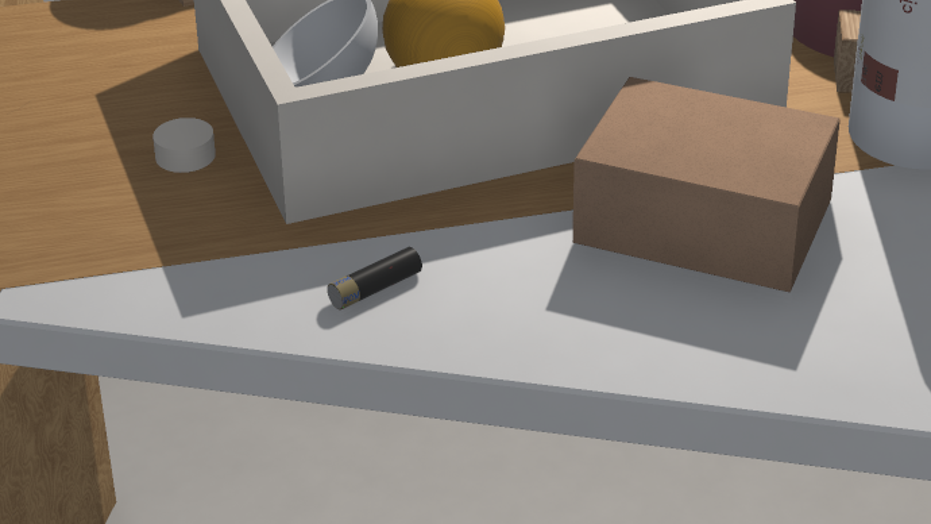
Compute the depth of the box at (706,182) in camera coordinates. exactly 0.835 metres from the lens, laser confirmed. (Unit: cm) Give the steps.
Depth: about 83.5 cm (given)
So the depth is 83.5 cm.
